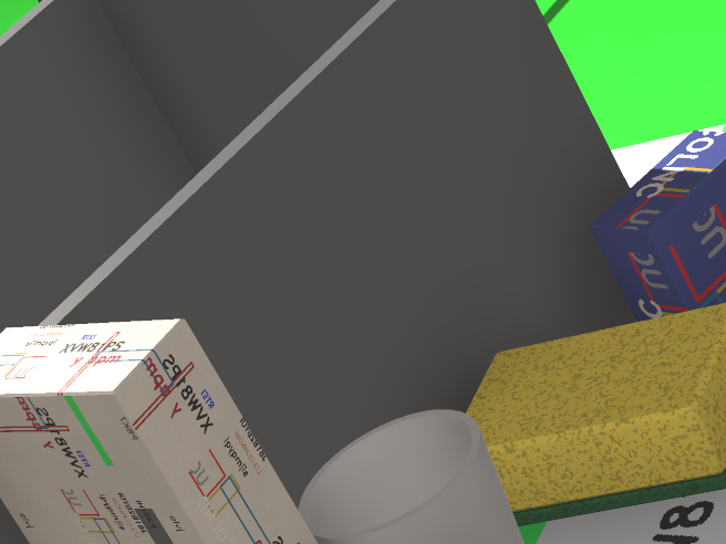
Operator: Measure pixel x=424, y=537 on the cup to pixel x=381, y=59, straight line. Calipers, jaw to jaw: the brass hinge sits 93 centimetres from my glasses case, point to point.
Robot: 22.5 centimetres
